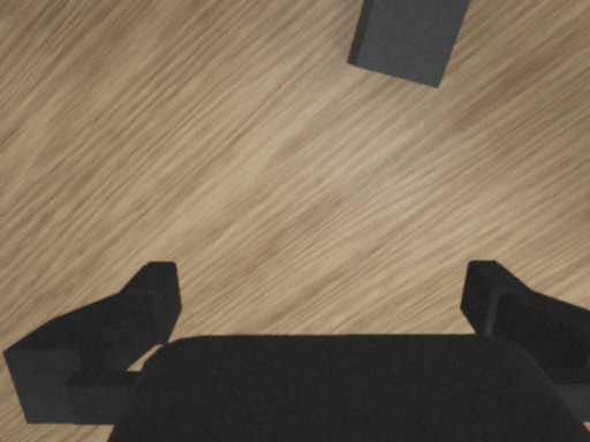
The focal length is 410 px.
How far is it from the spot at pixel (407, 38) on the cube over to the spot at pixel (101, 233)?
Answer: 32.2 cm
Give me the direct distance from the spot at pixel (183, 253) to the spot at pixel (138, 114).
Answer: 13.9 cm
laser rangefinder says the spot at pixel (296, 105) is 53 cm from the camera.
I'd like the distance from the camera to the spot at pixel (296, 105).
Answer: 53 cm
